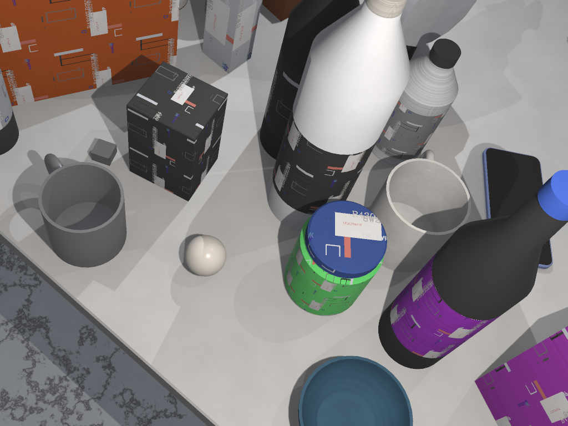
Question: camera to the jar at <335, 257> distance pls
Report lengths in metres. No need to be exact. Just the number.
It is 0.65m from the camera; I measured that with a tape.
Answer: 0.65

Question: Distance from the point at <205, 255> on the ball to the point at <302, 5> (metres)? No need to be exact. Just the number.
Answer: 0.29

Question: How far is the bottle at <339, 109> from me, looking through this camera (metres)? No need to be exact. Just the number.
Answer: 0.59

